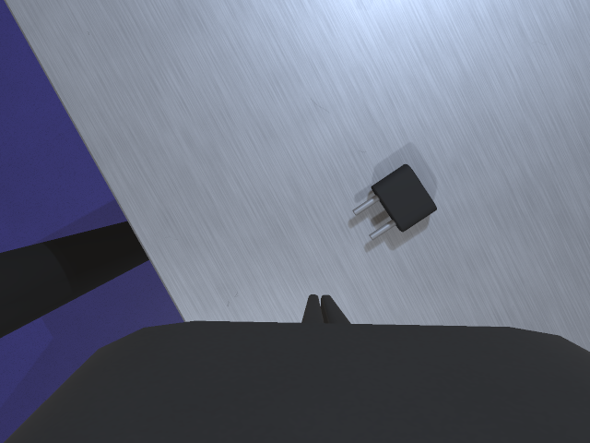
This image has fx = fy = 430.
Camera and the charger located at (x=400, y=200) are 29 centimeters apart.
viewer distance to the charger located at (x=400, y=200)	29 centimeters.
